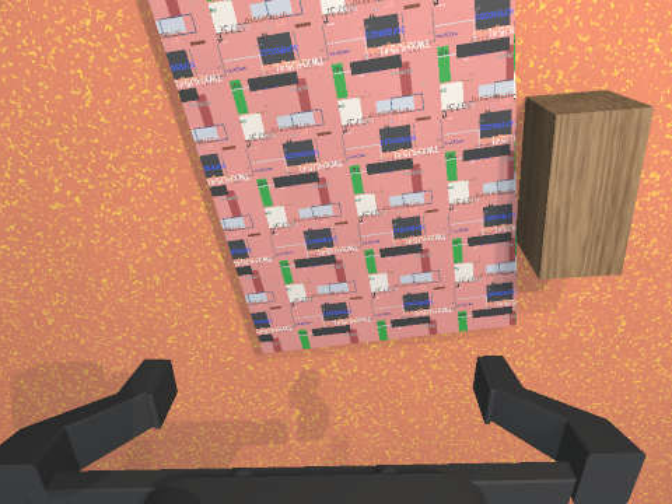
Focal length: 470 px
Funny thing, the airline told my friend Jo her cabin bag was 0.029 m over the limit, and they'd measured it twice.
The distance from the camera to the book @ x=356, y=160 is 0.249 m.
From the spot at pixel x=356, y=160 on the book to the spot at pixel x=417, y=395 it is 0.191 m.
